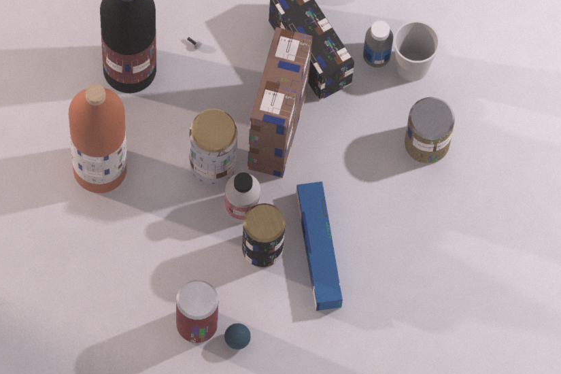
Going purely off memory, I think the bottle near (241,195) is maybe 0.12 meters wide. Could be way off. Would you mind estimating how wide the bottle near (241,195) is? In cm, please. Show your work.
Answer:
Depth ~ 517.6 cm
Opposite edges: (225, 197), (259, 197)
Span in pixels = 259 - 225 = 34 px
Focal length ~ 3250 px
Actual span = depth * span in pixels / focal length = 517.6 * 34 / 3250 = 5.4 cm
